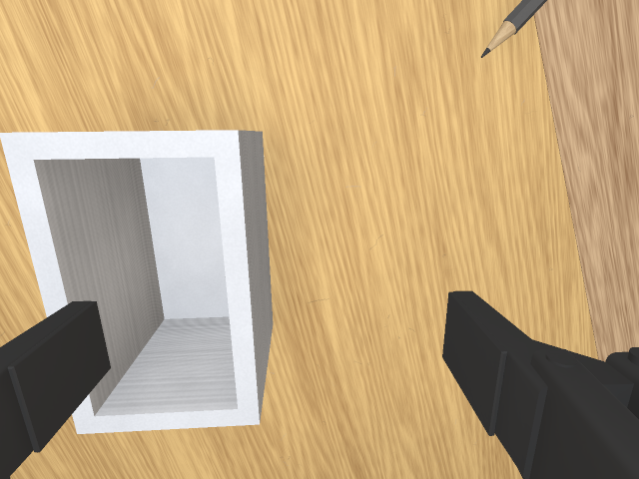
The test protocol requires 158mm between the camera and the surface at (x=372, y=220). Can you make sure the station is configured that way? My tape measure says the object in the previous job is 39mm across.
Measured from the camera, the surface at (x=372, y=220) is 178mm away.
